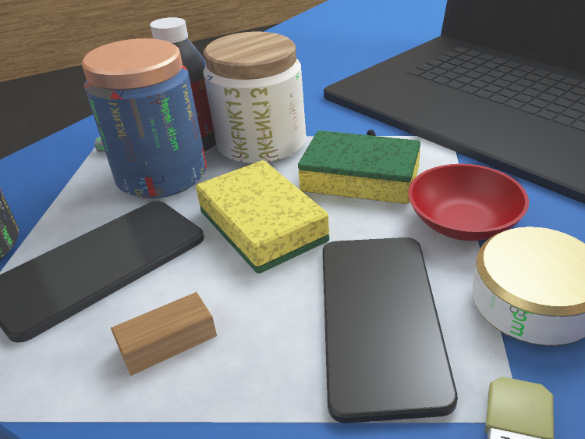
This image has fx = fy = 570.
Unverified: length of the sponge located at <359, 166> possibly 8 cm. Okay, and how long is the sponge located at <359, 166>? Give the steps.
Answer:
Distance from the camera: about 47.8 cm
Edges: (301, 158), (416, 172)
Size in the image = sqrt((416 - 301)^2 + (172 - 158)^2) = 116 px
Actual size = distance from the camera * size in the image / focal length = 47.8 * 116 / 570 = 9.7 cm
